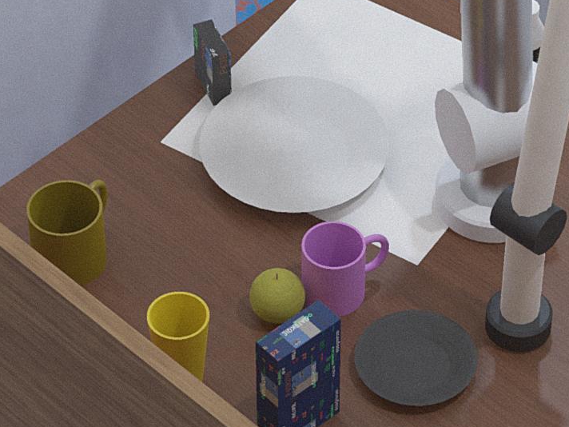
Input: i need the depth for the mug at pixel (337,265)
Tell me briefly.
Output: It's 3.11 metres away.
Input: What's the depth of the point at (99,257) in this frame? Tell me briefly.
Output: Around 3.09 metres.
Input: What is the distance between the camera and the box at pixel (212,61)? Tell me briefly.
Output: About 3.25 metres from the camera.
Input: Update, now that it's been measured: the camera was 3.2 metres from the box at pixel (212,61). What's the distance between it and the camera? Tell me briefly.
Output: The camera is 3.2 metres from the box at pixel (212,61).
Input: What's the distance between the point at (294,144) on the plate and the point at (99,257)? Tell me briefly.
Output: It comes to 0.31 metres.
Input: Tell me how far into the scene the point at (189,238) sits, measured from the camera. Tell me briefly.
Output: That's 3.11 metres.
